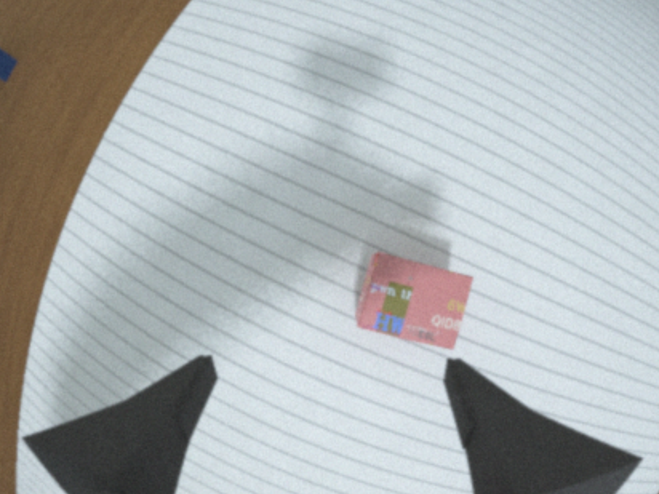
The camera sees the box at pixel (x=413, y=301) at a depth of 8.5 in.
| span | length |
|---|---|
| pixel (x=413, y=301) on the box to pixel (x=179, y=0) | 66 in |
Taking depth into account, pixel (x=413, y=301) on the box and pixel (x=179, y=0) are 66 in apart.
